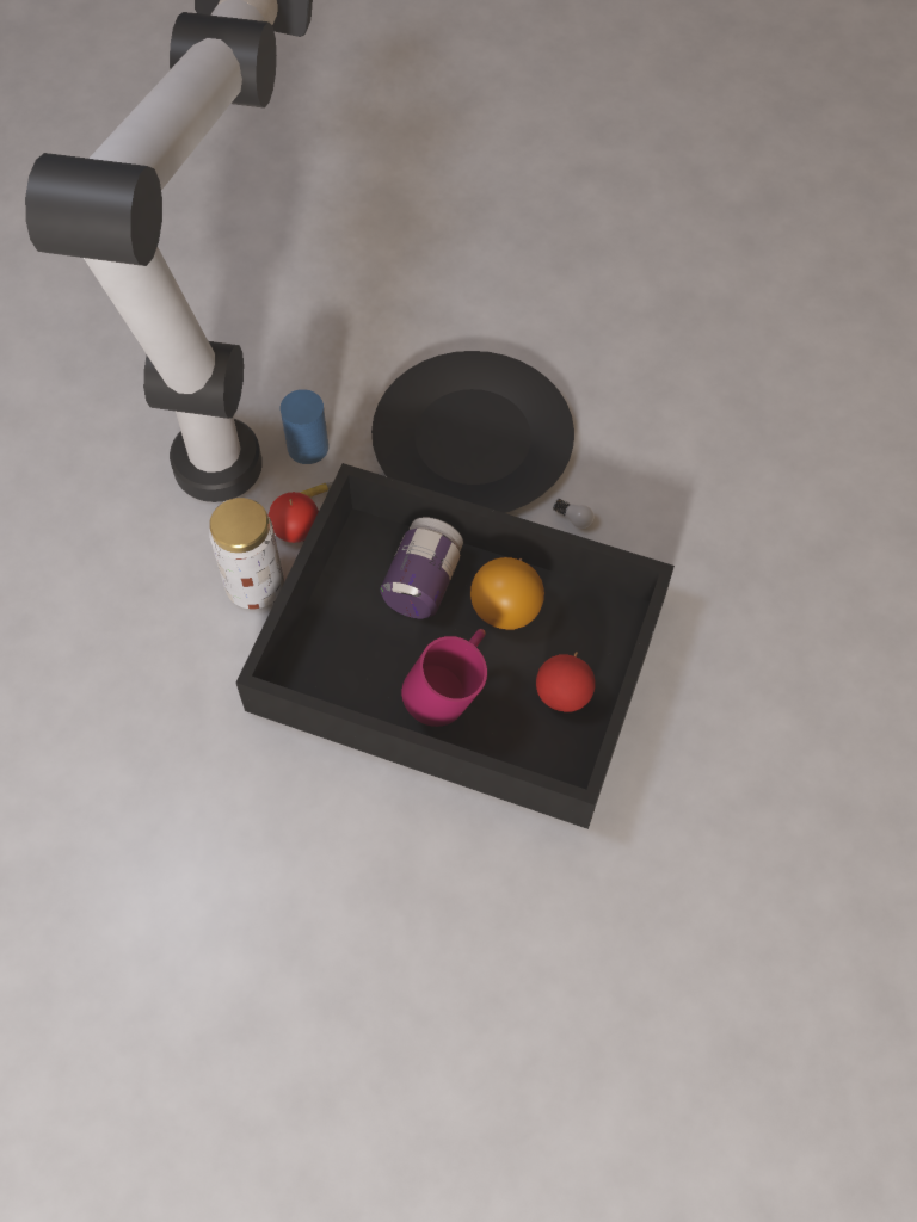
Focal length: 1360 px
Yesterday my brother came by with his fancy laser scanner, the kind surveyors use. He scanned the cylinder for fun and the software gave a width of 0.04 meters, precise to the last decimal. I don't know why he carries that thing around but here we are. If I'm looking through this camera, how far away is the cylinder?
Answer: 1.34 meters
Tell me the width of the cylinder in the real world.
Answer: 0.04 meters
